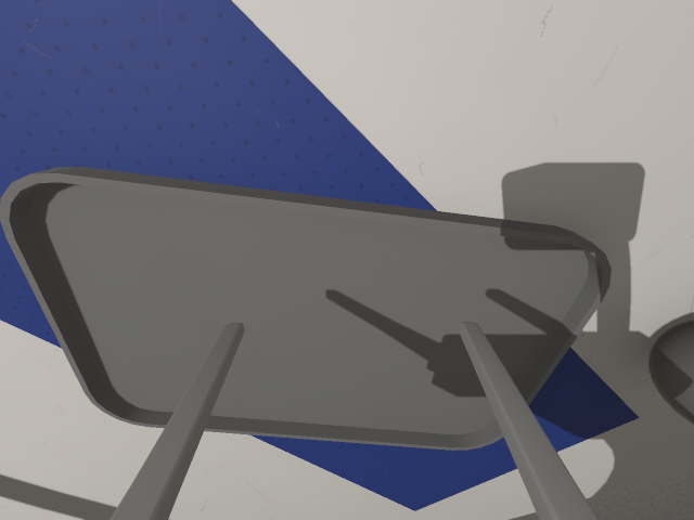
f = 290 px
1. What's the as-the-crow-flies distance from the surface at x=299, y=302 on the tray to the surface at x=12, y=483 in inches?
14.3 inches
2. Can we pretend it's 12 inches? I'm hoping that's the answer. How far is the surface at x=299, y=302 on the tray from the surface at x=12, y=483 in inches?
14.3 inches
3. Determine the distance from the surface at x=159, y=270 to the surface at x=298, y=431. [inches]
5.8 inches
